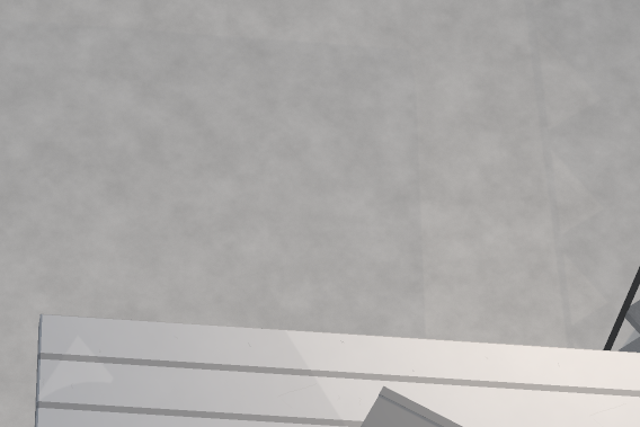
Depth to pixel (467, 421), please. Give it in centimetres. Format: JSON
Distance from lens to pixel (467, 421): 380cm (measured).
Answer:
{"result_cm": 380}
